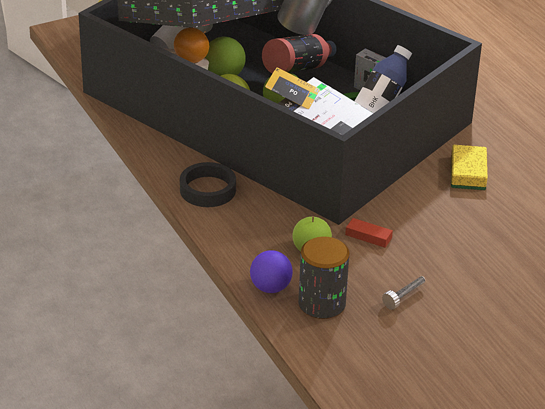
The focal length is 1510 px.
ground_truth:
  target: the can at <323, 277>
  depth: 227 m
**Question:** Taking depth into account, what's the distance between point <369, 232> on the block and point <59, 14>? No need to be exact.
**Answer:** around 177 cm

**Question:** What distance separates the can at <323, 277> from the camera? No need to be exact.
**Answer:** I think there's been a mix-up: it looks like 227 cm, not 227 m.

